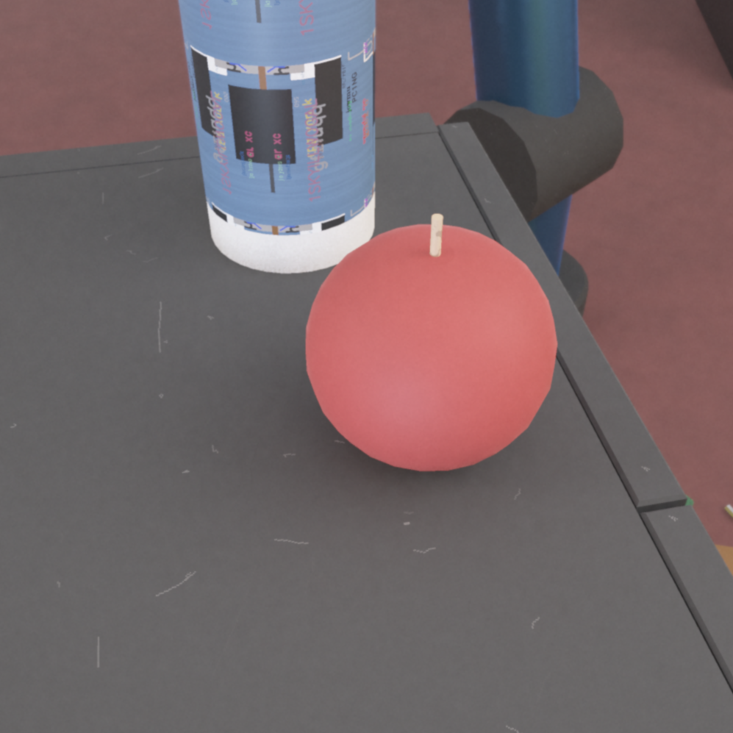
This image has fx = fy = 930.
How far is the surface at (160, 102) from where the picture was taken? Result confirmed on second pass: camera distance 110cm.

110cm

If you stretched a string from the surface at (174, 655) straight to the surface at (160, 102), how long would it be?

approximately 99.1cm

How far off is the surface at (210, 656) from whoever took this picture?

approximately 20.6cm

